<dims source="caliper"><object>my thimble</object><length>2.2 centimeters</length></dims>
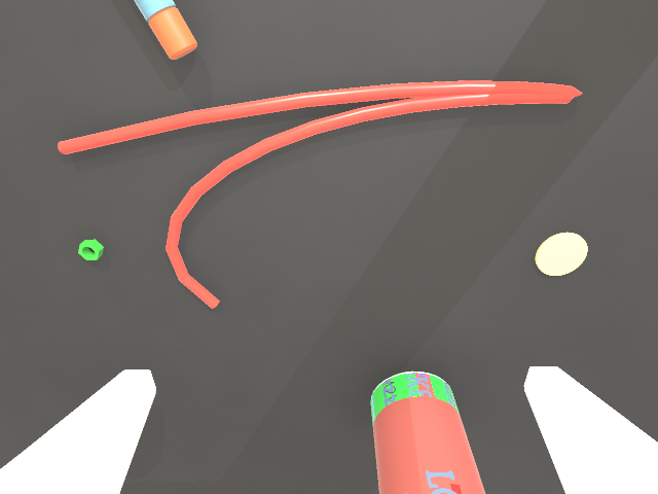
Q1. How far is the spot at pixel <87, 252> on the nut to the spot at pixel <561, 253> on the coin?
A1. About 24.7 centimeters

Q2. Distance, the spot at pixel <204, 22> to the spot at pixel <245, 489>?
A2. About 32.5 centimeters

